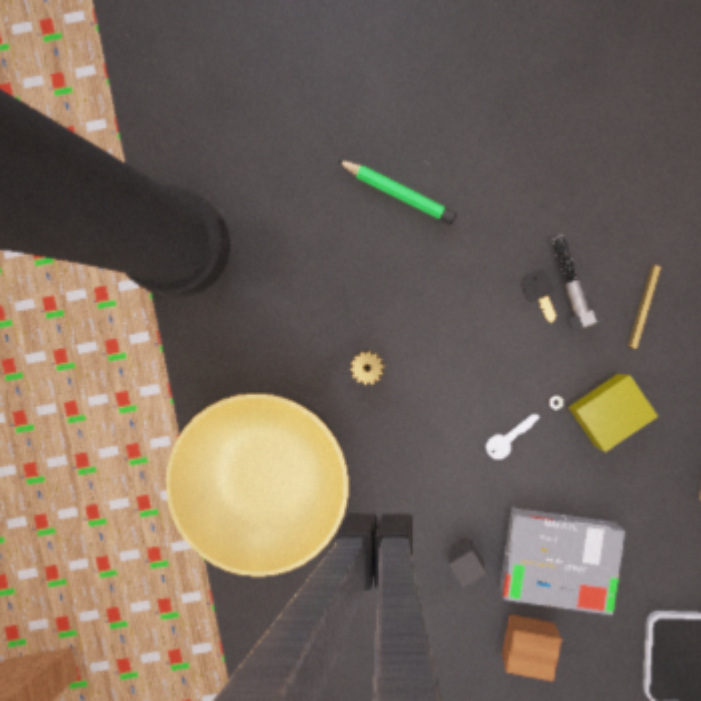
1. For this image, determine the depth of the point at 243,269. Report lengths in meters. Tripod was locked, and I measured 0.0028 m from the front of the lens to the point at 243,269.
0.0028 m can't be right. It looks like about 0.406 m.
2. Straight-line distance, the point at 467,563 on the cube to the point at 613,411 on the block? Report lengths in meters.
Approximately 0.172 m
